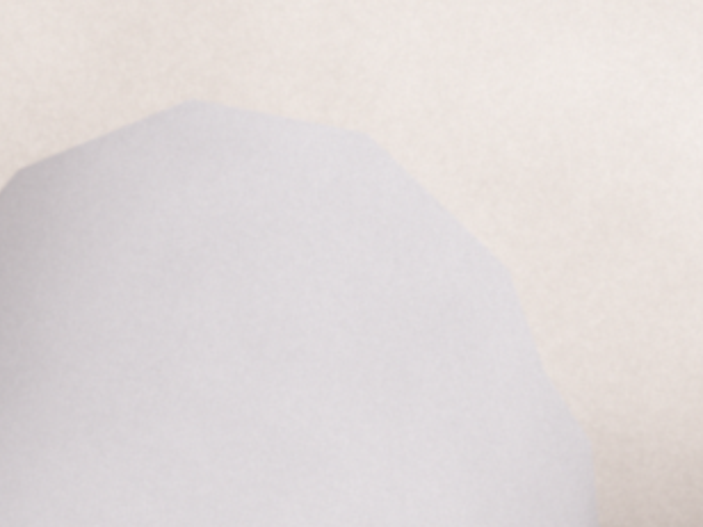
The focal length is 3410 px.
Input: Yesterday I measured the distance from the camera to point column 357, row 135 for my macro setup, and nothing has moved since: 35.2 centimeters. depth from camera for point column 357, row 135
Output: 35.2 centimeters
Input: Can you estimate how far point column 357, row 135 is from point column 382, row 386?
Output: About 3 centimeters
